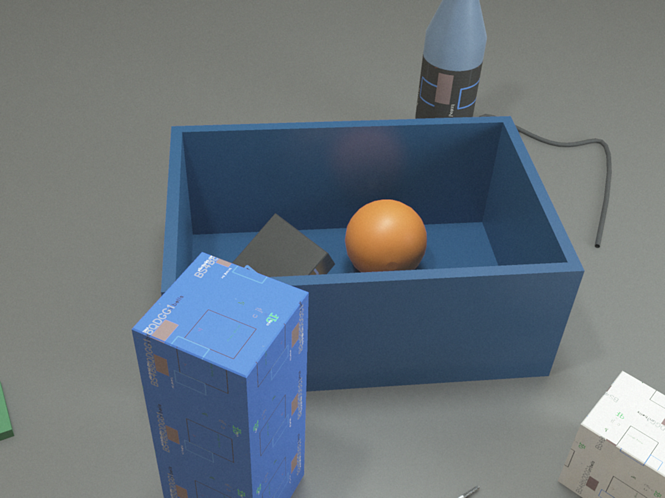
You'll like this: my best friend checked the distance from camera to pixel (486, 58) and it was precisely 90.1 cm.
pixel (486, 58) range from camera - 90.1 cm
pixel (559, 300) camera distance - 52.2 cm
